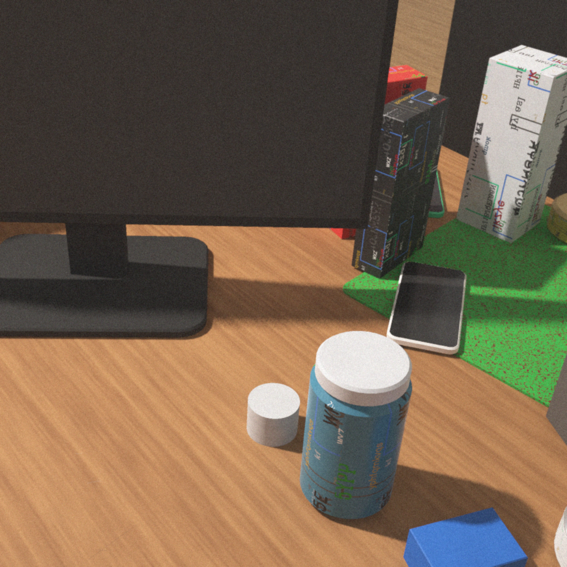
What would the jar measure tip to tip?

~13.6 centimetres

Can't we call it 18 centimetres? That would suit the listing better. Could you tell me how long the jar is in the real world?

~13.6 centimetres

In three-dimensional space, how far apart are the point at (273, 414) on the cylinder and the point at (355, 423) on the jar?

~11.6 centimetres

